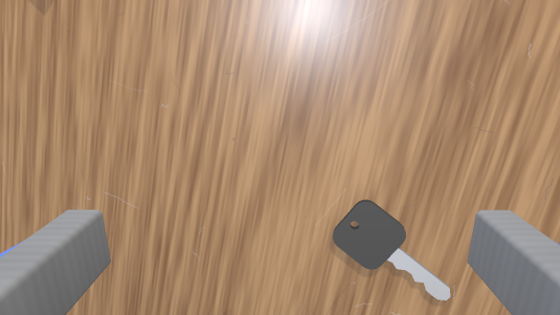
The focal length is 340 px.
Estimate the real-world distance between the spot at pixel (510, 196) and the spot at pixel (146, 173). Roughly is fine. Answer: 7 inches.
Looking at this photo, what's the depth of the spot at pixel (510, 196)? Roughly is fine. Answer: 5 inches.
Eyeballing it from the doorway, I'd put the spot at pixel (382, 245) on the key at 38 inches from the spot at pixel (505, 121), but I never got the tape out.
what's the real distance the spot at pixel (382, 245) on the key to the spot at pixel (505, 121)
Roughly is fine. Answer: 3 inches.
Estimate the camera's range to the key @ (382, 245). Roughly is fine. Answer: 6 inches.
